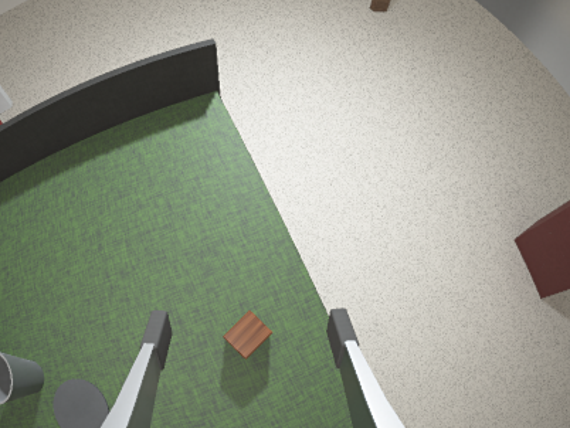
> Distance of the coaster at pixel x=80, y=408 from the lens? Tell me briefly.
The range from the camera to the coaster at pixel x=80, y=408 is 345 millimeters.
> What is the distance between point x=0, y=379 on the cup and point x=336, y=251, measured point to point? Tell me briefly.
The direct distance between point x=0, y=379 on the cup and point x=336, y=251 works out to 1295 millimeters.
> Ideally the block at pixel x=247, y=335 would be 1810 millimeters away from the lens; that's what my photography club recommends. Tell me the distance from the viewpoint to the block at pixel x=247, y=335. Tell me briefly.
The range from the camera to the block at pixel x=247, y=335 is 386 millimeters.
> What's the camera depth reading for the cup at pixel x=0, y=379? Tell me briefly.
The cup at pixel x=0, y=379 has a depth from the camera of 299 millimeters.
